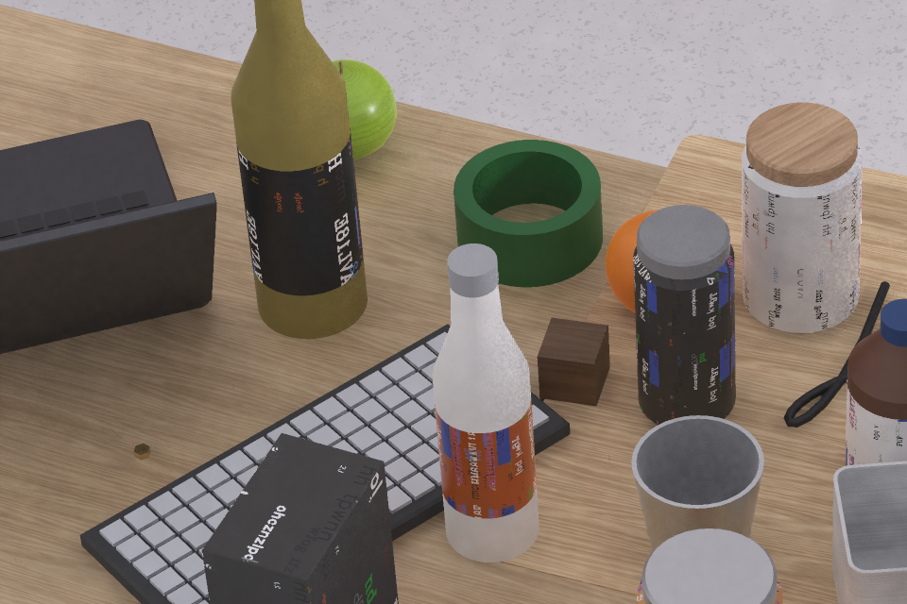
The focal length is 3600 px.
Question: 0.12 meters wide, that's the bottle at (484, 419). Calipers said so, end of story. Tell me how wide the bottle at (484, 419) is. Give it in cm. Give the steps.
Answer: Physical size: about 12.0 cm (your figure)
Answer: 12.0 cm
